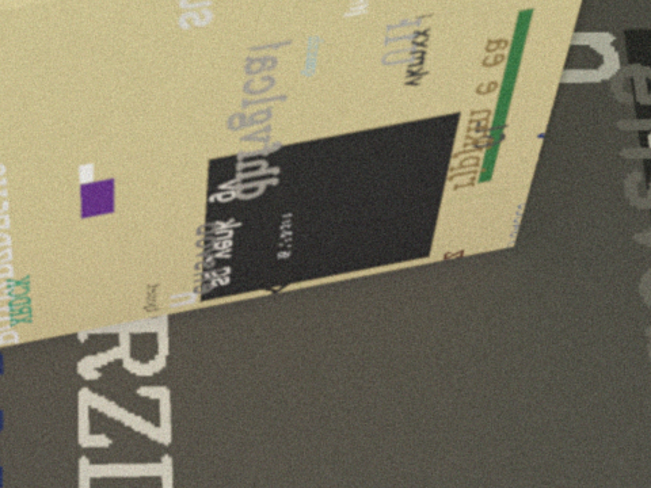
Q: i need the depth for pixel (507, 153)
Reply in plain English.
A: Around 0.28 metres.
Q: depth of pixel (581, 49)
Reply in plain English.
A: It's roughly 0.317 metres from the lens.
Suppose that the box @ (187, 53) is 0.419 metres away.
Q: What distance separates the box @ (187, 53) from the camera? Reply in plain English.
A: The stated value is 0.419 metres.
